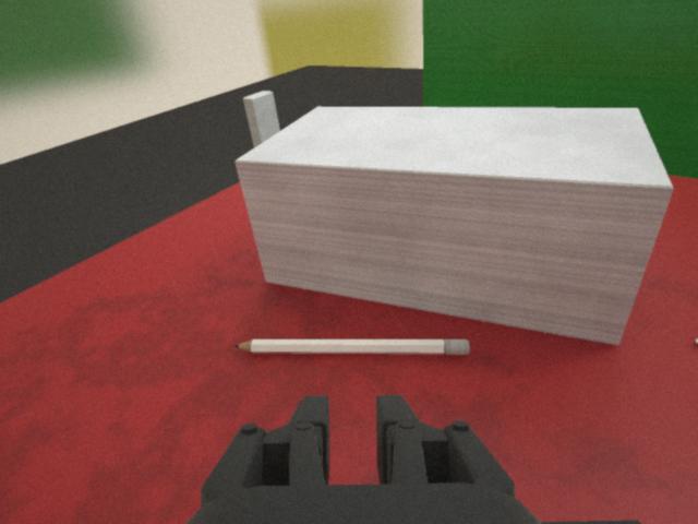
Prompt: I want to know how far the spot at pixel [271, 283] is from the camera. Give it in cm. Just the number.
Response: 30

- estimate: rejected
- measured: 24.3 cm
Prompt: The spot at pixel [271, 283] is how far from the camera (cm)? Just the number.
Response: 24.3

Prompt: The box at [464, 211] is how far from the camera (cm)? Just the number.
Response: 17.3

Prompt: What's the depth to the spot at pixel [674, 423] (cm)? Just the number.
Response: 15

